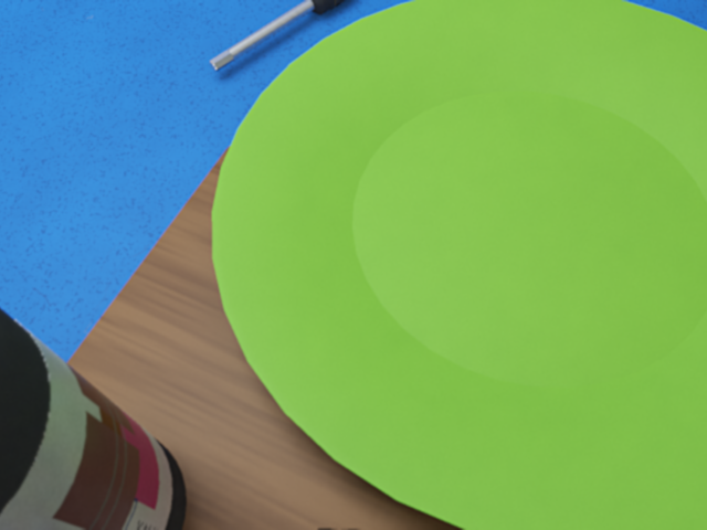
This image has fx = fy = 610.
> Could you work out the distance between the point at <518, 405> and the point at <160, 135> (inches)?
7
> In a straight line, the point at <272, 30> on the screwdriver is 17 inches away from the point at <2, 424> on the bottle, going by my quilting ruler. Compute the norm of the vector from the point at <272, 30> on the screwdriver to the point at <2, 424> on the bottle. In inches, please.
17
